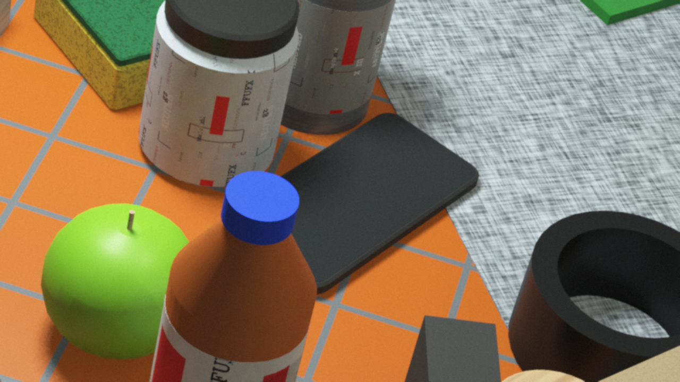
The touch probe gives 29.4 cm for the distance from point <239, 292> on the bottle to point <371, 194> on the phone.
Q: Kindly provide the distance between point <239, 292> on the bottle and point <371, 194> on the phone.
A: 29.4 cm
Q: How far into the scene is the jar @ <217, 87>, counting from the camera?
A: 118.4 cm
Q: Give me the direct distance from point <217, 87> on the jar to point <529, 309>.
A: 22 cm
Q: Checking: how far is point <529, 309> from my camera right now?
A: 115.8 cm
